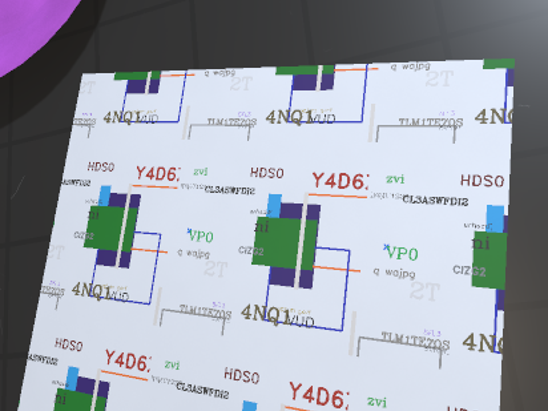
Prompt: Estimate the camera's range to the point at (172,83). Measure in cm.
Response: 27 cm

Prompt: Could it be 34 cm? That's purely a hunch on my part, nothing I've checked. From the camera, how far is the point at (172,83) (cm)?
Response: 27 cm

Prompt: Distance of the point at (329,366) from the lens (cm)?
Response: 21.9 cm

